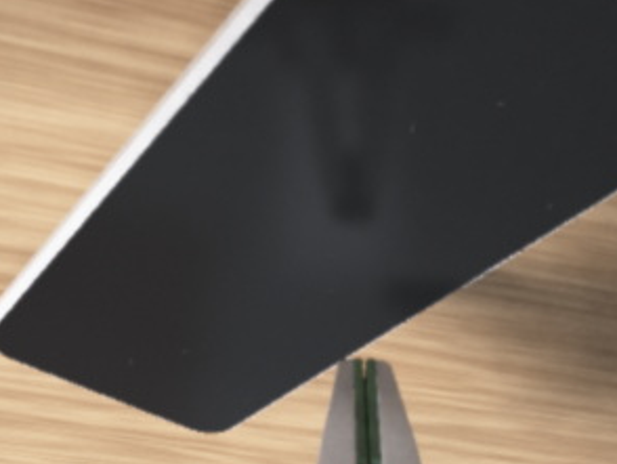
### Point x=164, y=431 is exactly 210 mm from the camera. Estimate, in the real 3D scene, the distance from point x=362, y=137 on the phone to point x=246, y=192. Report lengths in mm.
26 mm

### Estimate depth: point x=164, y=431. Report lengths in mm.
210 mm

